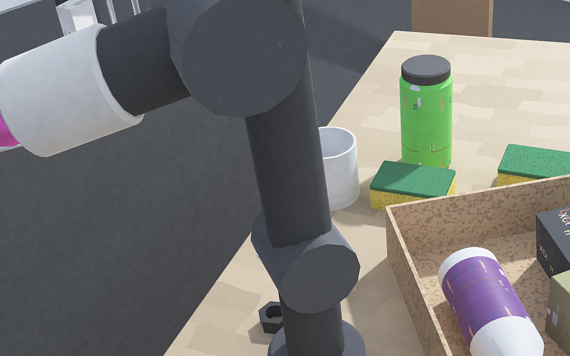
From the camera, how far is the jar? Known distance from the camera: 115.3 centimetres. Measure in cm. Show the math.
Distance = 115.3 cm (as stated)
So the depth is 115.3 cm.
